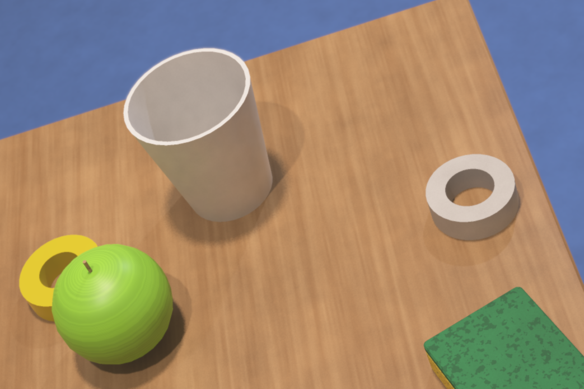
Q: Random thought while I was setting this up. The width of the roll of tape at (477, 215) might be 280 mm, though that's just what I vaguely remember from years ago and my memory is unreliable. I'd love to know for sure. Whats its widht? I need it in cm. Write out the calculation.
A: Distance ≈ 75.2 cm
Edge pixels: (429, 208), (515, 186)
Size in pixels = sqrt((515 - 429)^2 + (208 - 186)^2) = 89 px
Focal length ≈ 1160 px
Actual size = distance * size in pixels / focal length = 75.2 * 89 / 1160 = 5.8 cm
